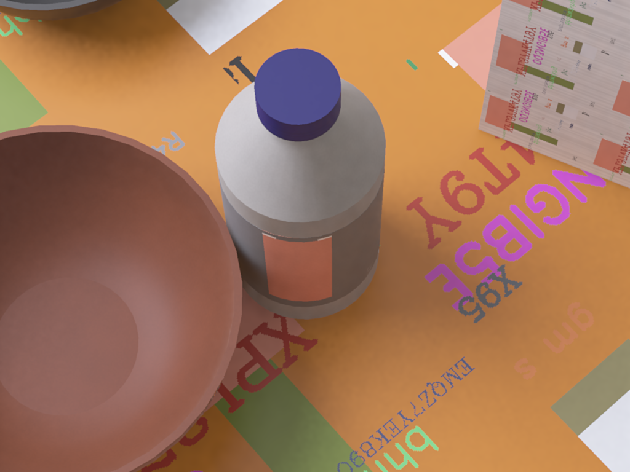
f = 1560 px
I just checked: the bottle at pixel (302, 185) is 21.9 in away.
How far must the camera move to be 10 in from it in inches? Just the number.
11.9

